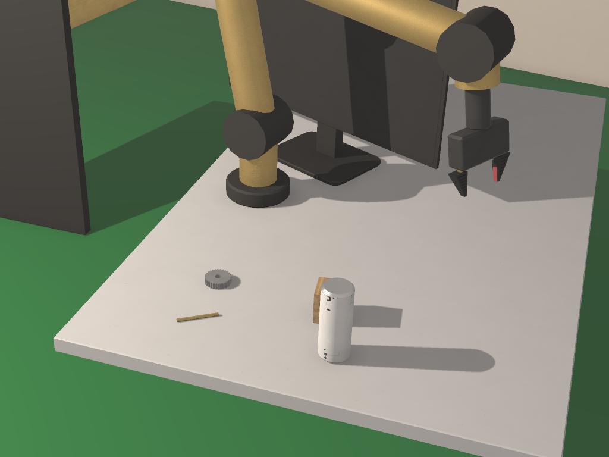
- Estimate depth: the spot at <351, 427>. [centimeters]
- 227 cm.
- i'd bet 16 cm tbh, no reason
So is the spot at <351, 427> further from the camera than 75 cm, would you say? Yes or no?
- Yes.
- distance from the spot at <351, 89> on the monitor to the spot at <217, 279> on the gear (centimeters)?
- 55 cm.
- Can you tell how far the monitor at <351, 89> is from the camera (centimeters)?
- 197 cm.
